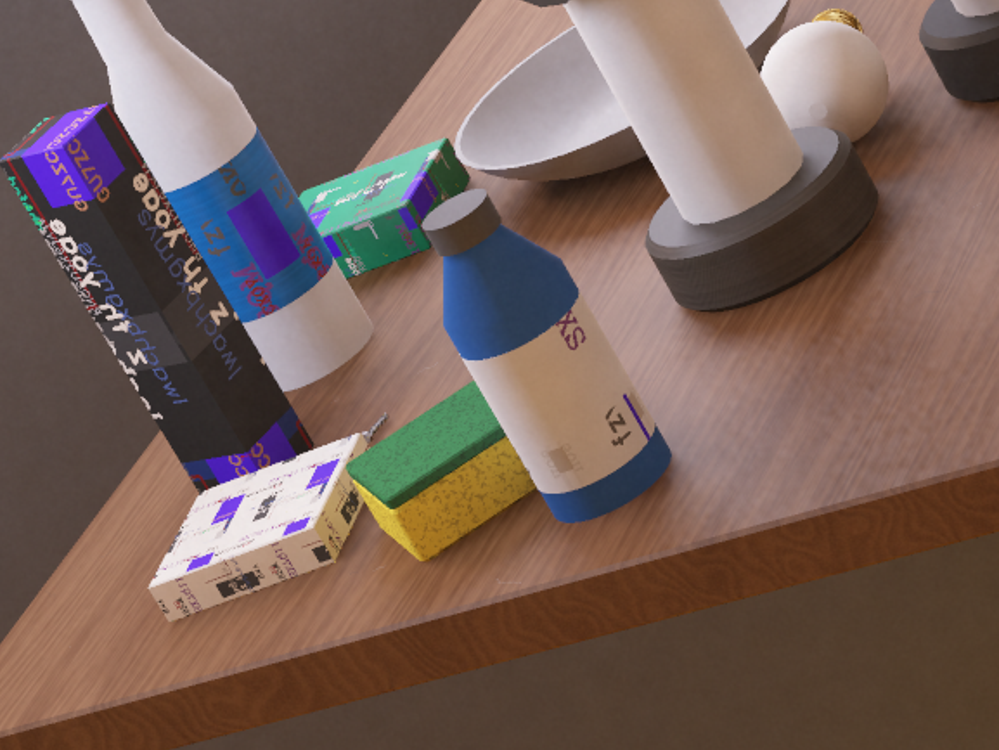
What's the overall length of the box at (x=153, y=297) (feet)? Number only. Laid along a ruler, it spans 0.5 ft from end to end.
0.5

